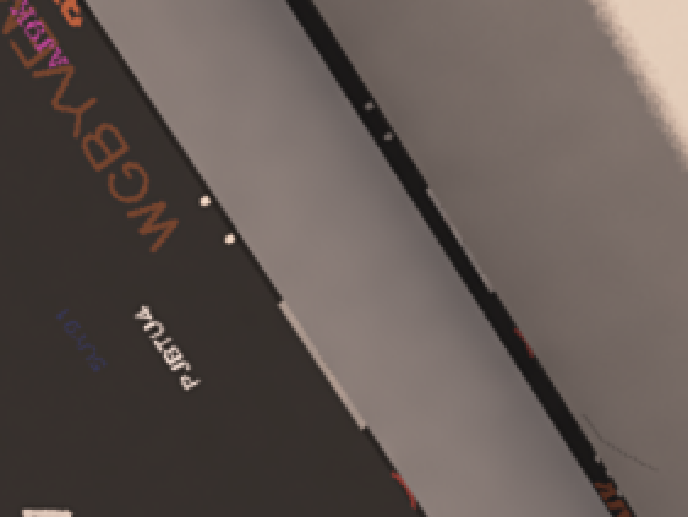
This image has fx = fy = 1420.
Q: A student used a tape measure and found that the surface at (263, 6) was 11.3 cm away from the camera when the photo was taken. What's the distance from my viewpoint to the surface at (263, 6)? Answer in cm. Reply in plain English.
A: According to the information above, 11.3 cm.
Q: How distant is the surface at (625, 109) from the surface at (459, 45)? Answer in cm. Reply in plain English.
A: 1.4 cm
